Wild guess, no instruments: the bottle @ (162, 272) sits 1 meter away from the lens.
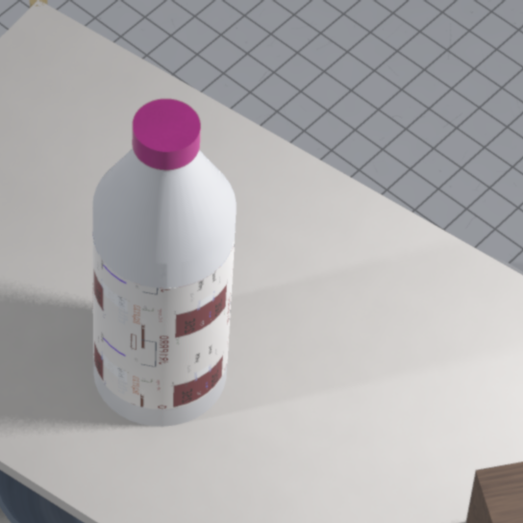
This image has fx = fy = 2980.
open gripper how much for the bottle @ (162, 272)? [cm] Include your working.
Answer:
Depth ≈ 135.2 cm
Edges: (92, 262), (233, 262)
Apparent size = 233 - 92 = 141 px
Real size = depth × apparent size / focal length = 135.2 × 141 / 2980 = 6.4 cm
